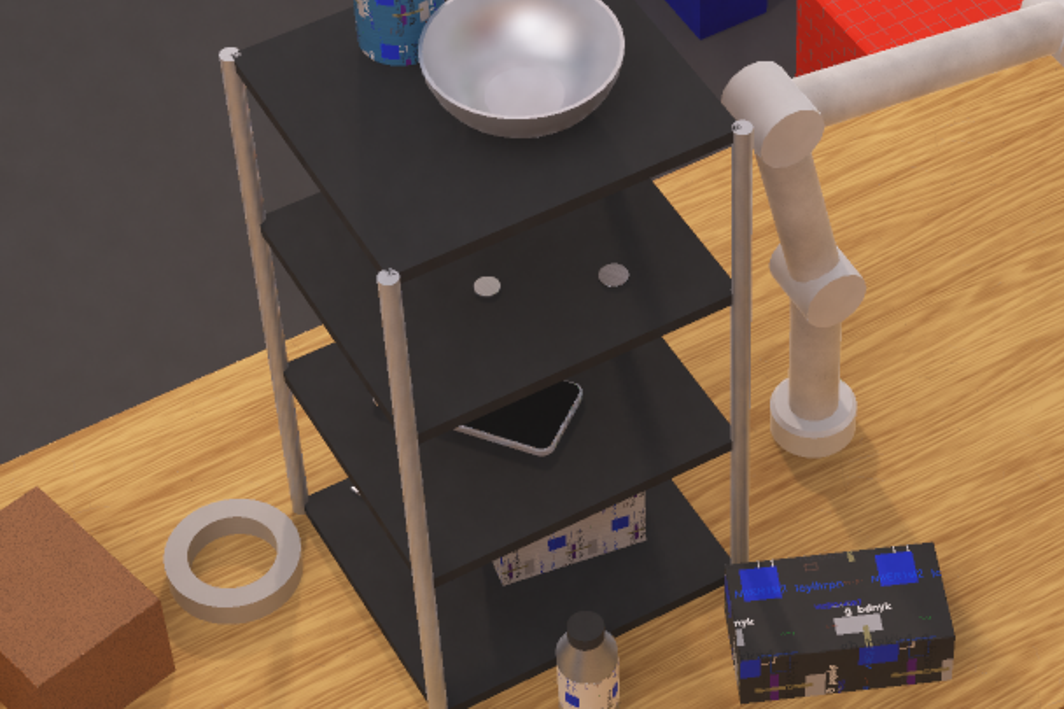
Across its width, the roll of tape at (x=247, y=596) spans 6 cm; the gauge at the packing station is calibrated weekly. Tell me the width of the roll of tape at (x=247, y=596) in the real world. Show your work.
True size: about 6.0 cm (given)
No estimate is needed, so the answer is 6.0 cm.
